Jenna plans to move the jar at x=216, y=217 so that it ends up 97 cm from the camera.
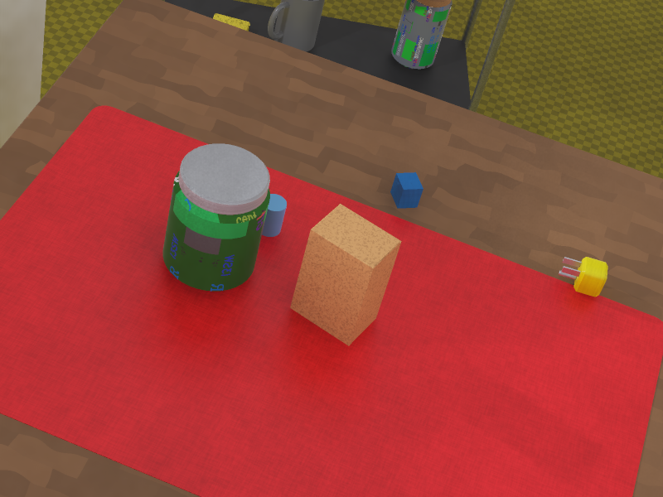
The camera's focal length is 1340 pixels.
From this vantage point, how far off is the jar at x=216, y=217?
108.1 cm
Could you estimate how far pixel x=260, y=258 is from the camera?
118.6 cm
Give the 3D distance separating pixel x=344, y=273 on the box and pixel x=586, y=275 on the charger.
25.6 cm
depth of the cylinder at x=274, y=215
118.8 cm
